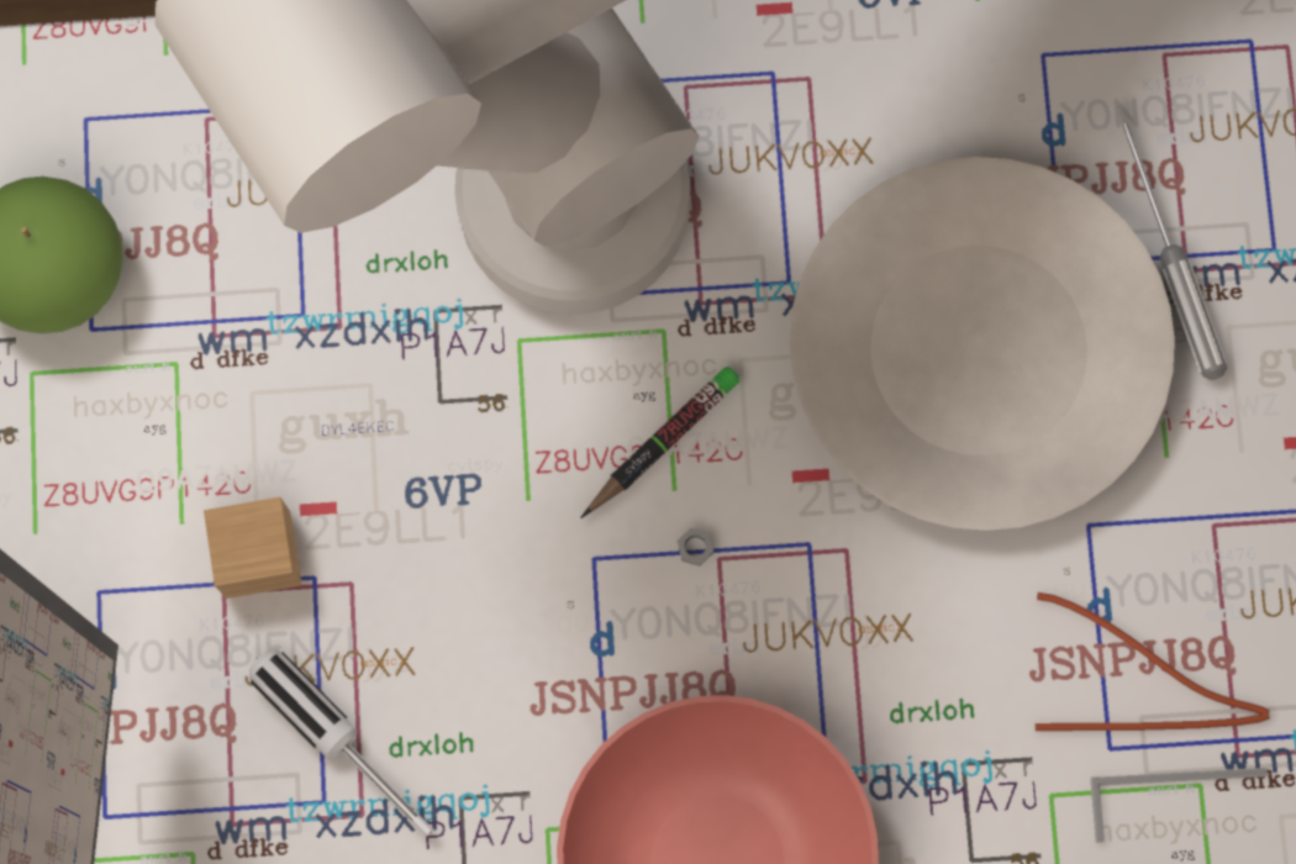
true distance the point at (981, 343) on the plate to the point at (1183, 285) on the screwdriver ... 0.1 m.
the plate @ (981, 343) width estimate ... 0.2 m.
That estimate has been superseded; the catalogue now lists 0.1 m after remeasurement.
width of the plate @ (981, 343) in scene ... 0.1 m.
